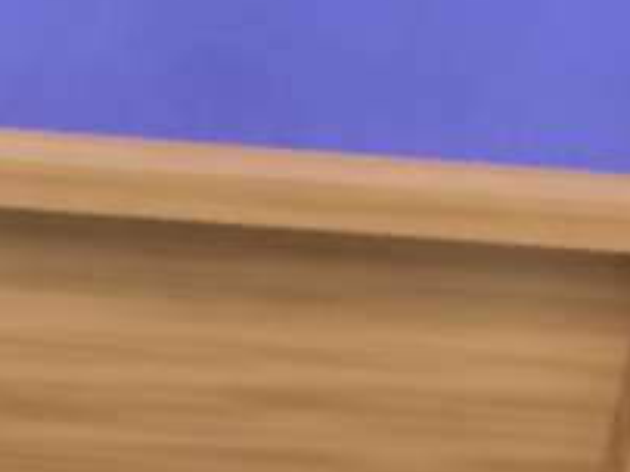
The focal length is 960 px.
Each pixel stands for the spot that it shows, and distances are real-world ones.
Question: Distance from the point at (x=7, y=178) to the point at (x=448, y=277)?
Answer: 6.2 cm or so.

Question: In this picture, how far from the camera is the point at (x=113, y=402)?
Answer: 14.6 cm.

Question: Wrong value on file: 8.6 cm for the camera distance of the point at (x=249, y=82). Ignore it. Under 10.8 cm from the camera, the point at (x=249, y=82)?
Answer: No.

